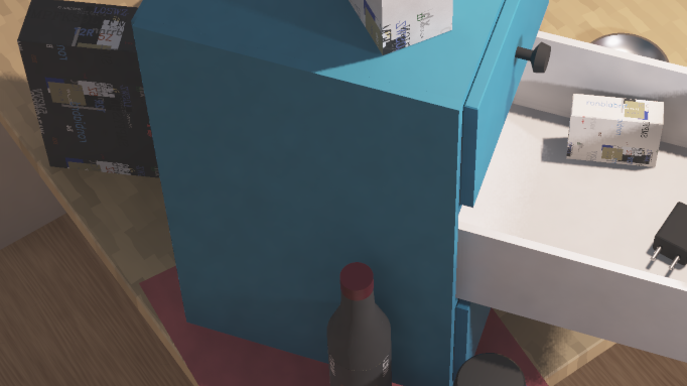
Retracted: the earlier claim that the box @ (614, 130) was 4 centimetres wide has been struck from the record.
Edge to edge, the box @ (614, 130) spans 9 centimetres.
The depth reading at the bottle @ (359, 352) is 164 centimetres.
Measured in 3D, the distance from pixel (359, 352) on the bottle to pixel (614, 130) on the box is 32 centimetres.
